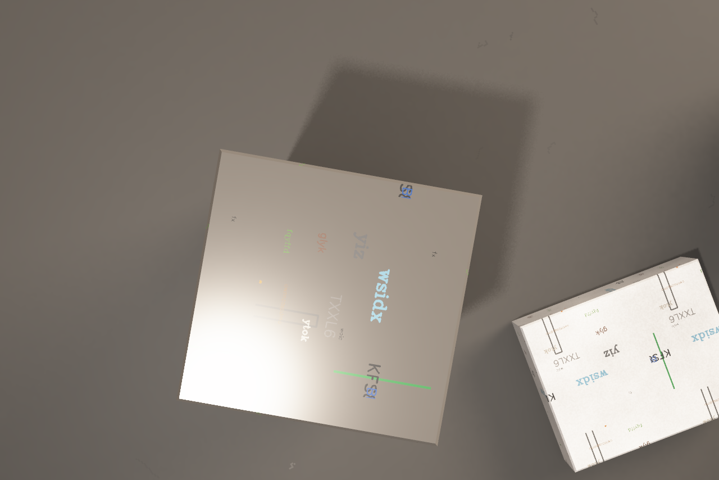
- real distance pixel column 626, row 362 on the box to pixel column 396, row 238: 221 millimeters
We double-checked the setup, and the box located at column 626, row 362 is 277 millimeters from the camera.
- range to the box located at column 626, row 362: 277 millimeters
